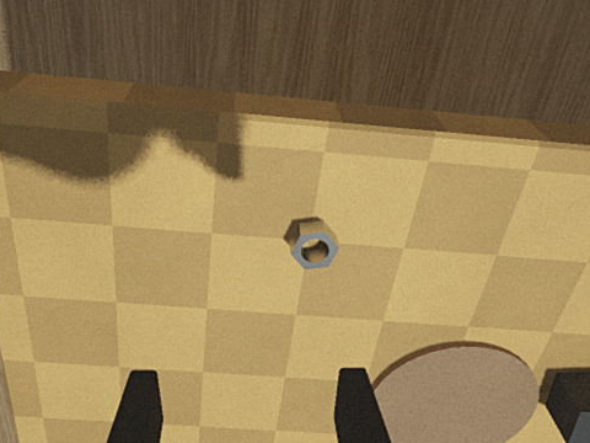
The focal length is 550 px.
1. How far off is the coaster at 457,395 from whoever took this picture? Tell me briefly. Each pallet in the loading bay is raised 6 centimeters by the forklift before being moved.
31 centimeters from the camera.
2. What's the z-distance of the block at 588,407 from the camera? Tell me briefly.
29 centimeters, roughly.
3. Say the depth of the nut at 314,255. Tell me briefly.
Somewhere near 26 centimeters.
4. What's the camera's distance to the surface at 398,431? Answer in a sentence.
It's roughly 33 centimeters from the lens.
